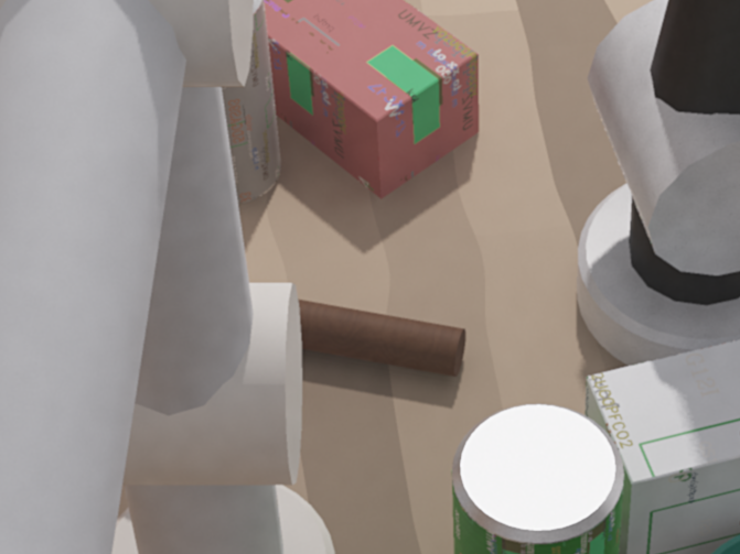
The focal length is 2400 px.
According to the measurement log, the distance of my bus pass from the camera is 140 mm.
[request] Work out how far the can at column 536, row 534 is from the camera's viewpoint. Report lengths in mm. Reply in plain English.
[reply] The range from the camera to the can at column 536, row 534 is 1006 mm.
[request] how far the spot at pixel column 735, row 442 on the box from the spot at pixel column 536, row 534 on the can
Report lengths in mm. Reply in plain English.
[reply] As the crow flies, the spot at pixel column 735, row 442 on the box to the spot at pixel column 536, row 534 on the can is 121 mm.
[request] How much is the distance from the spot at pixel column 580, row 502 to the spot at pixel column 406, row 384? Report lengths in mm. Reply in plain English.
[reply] The direct distance between the spot at pixel column 580, row 502 and the spot at pixel column 406, row 384 works out to 202 mm.
